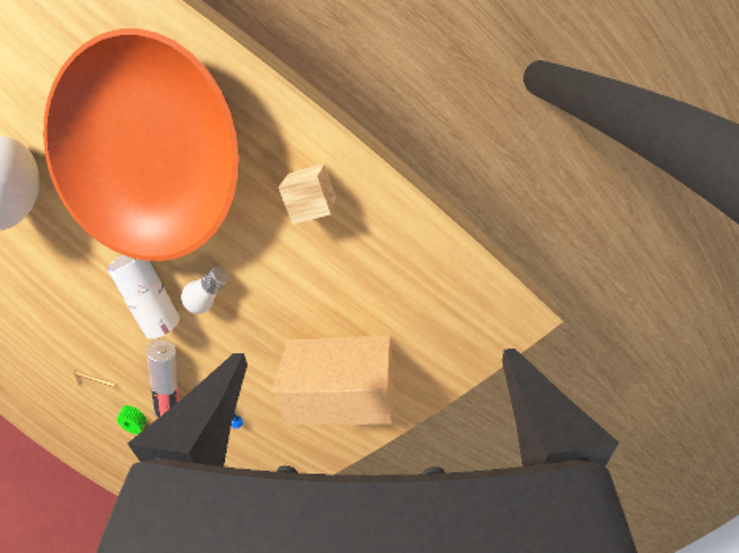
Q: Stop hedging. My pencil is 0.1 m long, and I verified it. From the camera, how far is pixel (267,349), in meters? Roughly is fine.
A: About 0.27 m.
